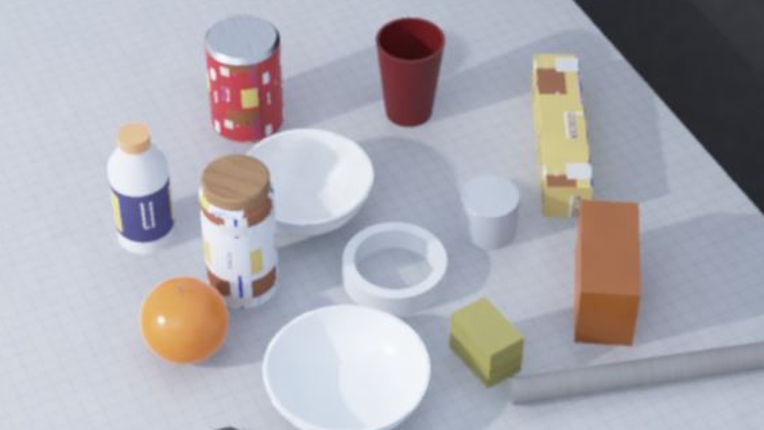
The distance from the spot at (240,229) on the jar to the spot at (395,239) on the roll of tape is 0.19m.
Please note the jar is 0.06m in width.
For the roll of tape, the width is 0.09m.
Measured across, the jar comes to 0.06m.
